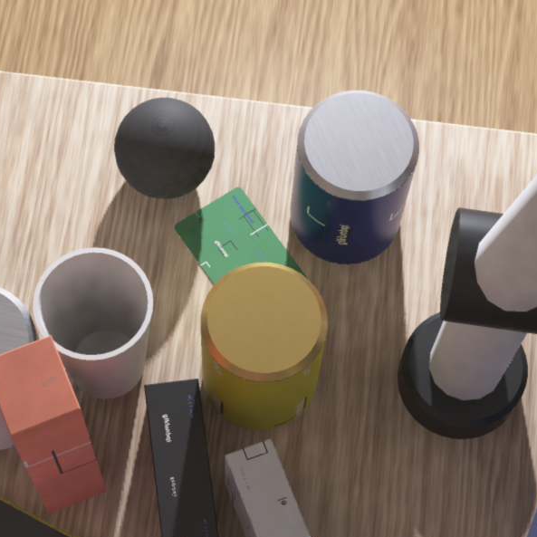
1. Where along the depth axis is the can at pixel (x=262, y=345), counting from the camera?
855 mm
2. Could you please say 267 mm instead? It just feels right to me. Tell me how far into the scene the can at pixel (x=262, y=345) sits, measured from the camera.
855 mm
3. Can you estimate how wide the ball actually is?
65 mm
